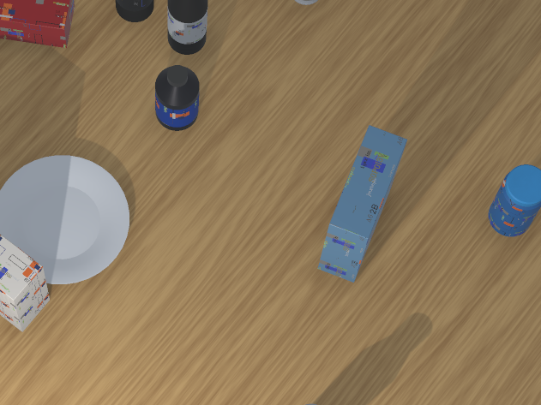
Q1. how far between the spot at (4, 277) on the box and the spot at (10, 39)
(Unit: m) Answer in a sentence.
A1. The vector from the spot at (4, 277) on the box to the spot at (10, 39) has a length of 0.47 m.

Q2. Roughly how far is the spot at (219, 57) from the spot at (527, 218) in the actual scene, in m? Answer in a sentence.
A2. The straight-line distance between the spot at (219, 57) and the spot at (527, 218) is 0.54 m.

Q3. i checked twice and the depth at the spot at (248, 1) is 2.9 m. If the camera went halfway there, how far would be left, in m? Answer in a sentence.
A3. It works out to 1.45 m.

